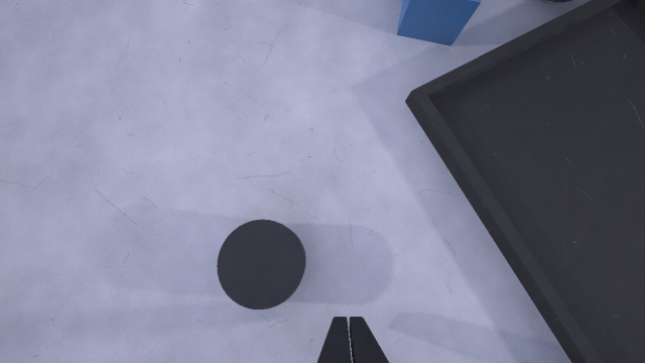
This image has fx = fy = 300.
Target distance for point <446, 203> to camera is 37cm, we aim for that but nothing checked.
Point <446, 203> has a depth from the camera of 17cm.
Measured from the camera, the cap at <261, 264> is 14cm away.
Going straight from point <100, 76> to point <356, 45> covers 16cm.
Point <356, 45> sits 19cm from the camera.
